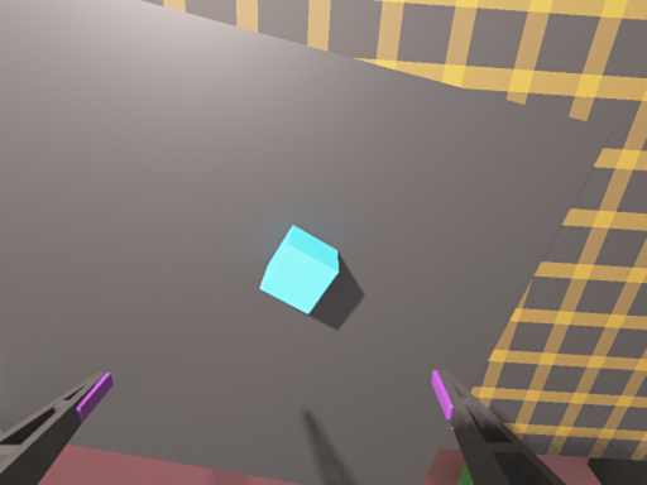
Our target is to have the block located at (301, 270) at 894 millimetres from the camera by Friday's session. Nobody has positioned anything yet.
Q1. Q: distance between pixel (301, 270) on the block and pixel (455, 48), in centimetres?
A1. The distance is about 13.7 cm.

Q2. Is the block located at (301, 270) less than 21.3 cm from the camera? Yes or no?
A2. yes

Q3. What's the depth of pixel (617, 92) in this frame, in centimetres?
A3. Roughly 17.4 cm.

